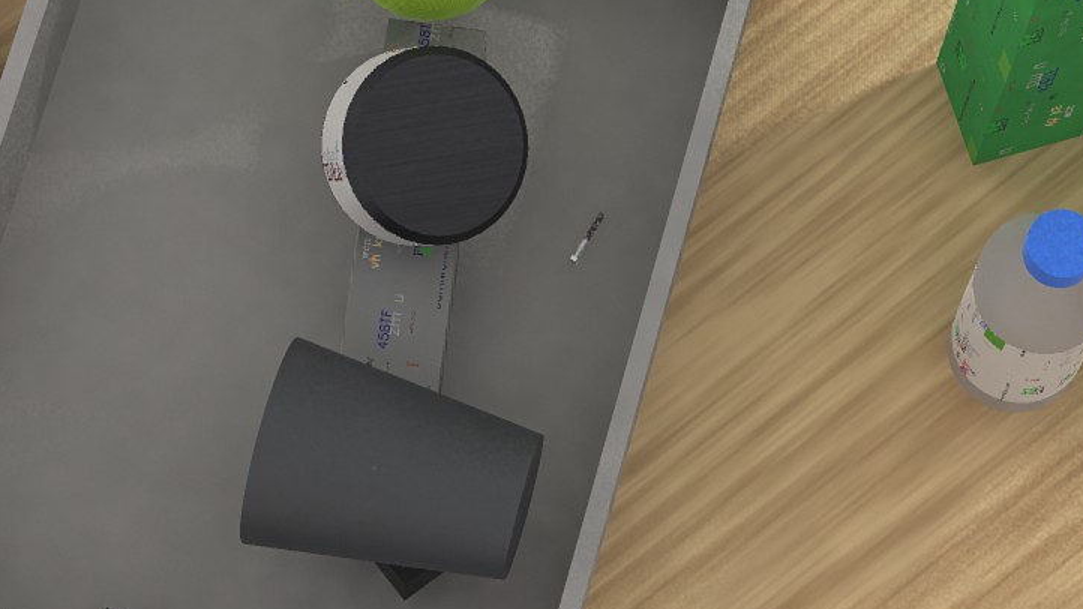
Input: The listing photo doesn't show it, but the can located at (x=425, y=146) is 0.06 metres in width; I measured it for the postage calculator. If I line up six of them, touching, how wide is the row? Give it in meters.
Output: 0.36 metres
